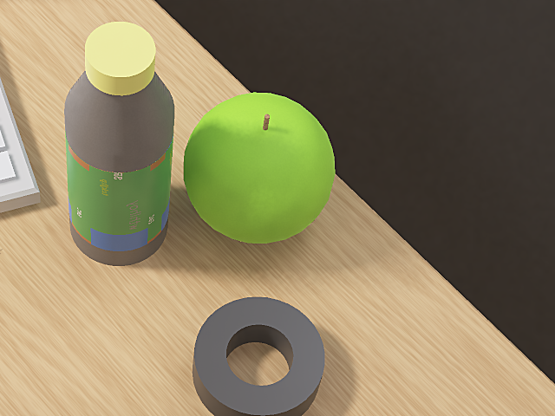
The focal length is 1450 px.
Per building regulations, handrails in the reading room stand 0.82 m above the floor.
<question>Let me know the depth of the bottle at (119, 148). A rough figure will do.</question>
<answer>0.64 m</answer>
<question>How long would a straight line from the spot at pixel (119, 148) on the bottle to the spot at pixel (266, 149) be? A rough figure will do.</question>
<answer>0.08 m</answer>
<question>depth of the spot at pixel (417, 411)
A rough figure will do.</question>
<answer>0.7 m</answer>
